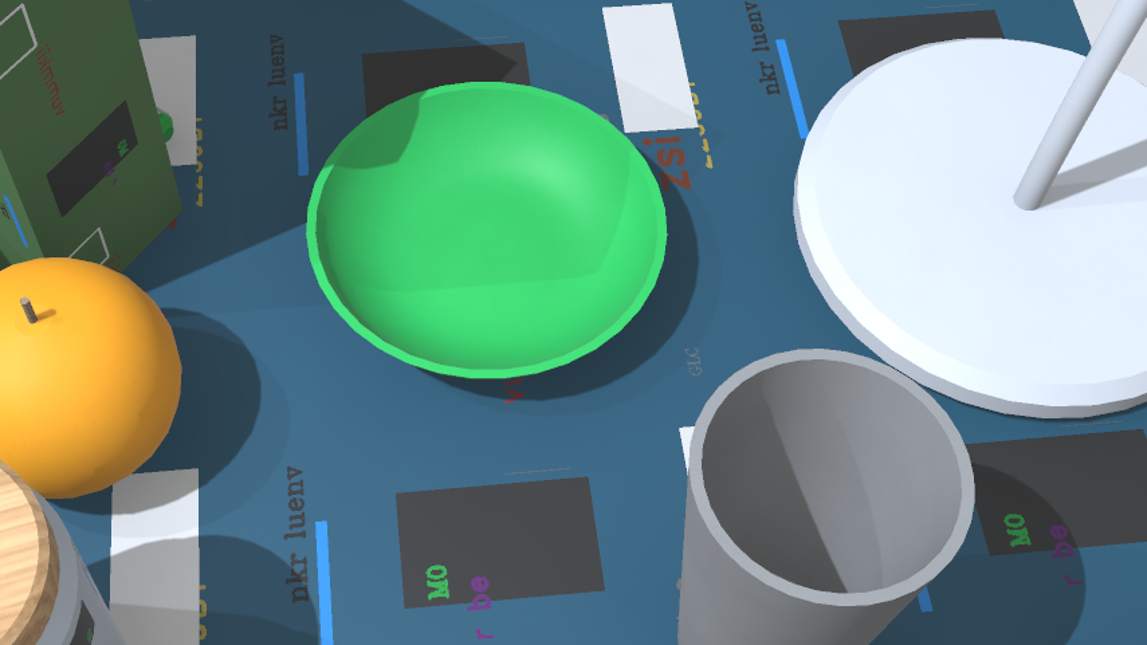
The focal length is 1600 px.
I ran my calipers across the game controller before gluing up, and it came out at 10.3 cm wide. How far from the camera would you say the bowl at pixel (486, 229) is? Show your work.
Physical size ~ 11.6 cm
Opposite edges: (306, 230), (666, 230)
Apparent size = 666 - 306 = 360 px
Distance = focal length * physical size / apparent size = 1600 * 11.6 / 360 = 51.6 cm
